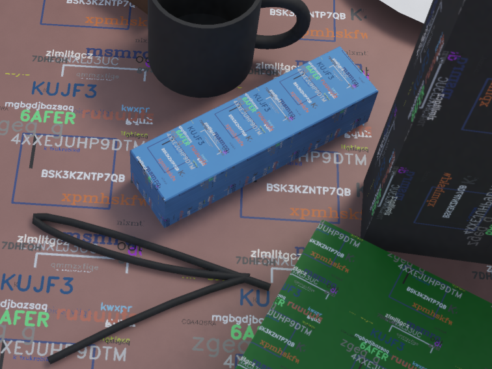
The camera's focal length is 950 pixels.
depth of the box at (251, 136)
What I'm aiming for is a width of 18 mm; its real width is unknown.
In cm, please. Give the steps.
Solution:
True span ≈ 5.7 cm
Endpoints: (235, 98), (273, 170)
Span in the image = √((273 - 235)² + (170 - 98)²) = 81 px
Distance = focal length · true span / span in the image = 950 · 5.7 / 81 = 66.9 cm
